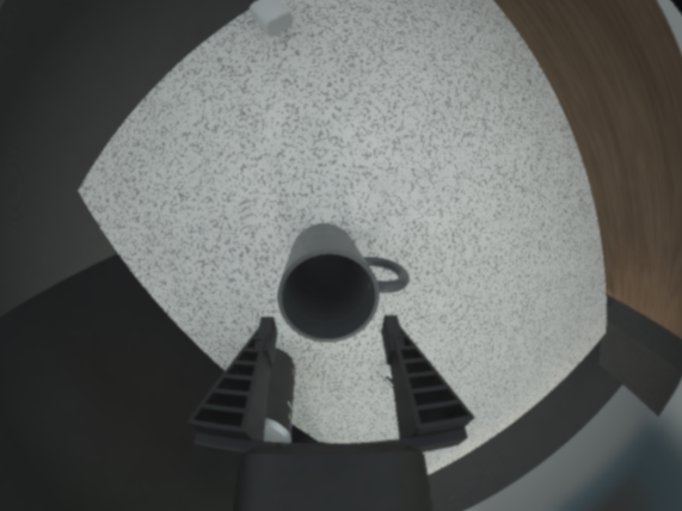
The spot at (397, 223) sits 0.283 m from the camera.
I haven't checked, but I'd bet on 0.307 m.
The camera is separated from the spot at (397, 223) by 0.283 m.
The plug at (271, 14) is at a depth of 0.181 m.
